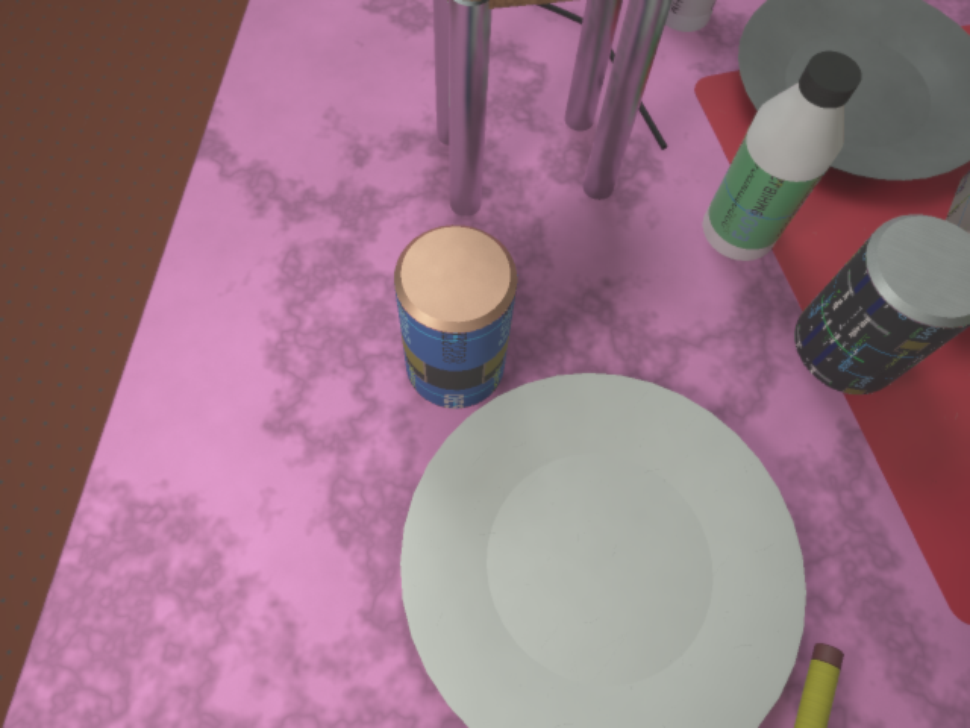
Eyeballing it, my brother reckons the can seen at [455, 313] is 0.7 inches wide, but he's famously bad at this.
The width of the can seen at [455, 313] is 2.4 inches.
